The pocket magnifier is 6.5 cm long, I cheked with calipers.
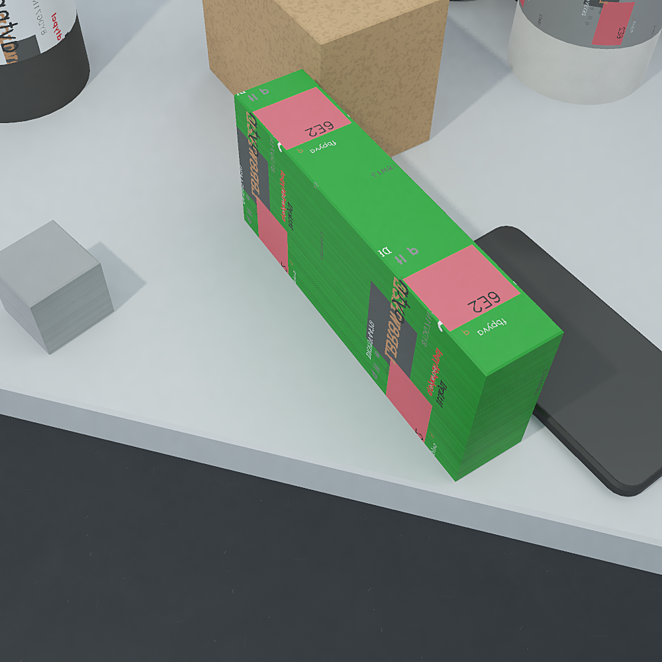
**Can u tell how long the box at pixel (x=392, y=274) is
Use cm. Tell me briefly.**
The span of the box at pixel (x=392, y=274) along its longest direction is 19.7 centimetres.

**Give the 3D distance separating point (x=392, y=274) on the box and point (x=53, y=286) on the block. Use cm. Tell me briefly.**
Going straight from point (x=392, y=274) on the box to point (x=53, y=286) on the block covers 15.7 centimetres.

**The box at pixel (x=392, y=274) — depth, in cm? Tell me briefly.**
The camera sees the box at pixel (x=392, y=274) at a depth of 34.4 centimetres.

